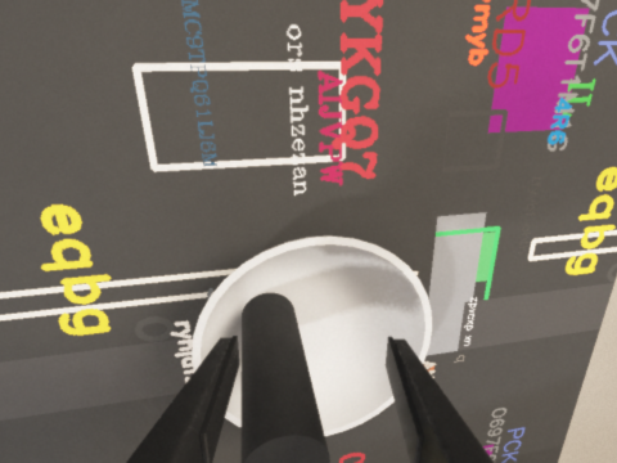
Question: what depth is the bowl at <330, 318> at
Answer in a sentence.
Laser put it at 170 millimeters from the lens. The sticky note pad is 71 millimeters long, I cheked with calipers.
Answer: That's given as 170 millimeters.

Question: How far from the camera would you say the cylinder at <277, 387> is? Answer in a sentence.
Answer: That's 107 millimeters.

